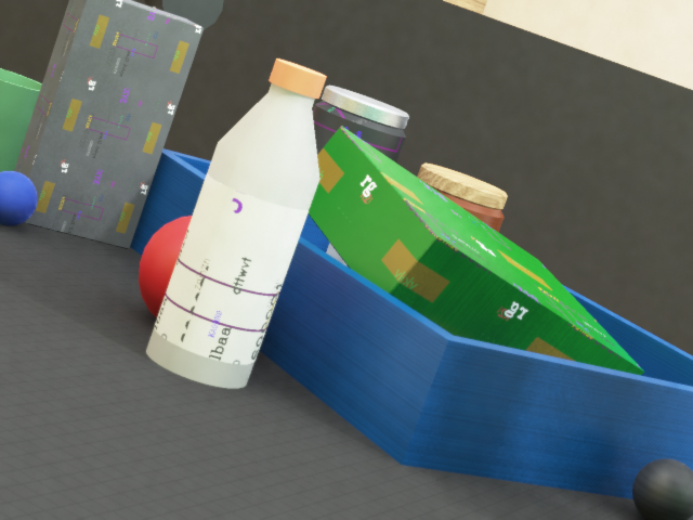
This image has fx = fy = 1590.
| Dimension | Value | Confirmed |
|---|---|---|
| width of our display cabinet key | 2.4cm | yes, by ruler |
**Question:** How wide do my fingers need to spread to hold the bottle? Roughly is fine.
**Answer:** Roughly 6cm

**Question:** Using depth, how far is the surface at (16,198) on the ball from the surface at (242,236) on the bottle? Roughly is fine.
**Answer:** Roughly 27cm

